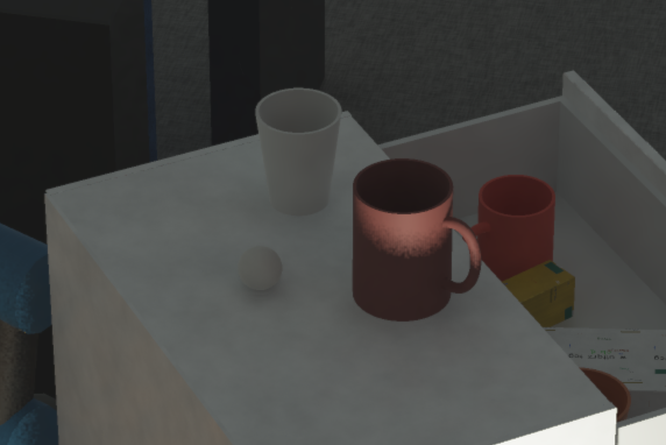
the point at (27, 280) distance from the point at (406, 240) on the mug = 46 centimeters
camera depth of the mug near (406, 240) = 312 centimeters
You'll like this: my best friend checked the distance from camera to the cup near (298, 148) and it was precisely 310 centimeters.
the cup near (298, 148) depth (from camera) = 310 centimeters
